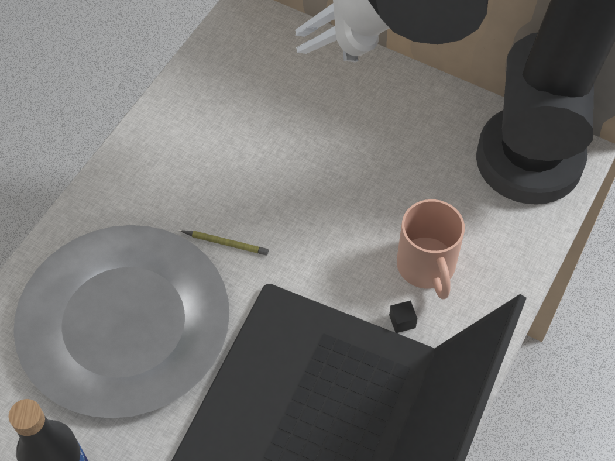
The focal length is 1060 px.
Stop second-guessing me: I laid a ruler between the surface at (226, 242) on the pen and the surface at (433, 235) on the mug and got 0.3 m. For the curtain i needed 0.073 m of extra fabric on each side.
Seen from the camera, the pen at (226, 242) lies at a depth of 1.5 m.
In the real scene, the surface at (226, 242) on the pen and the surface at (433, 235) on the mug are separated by 0.3 m, point to point.
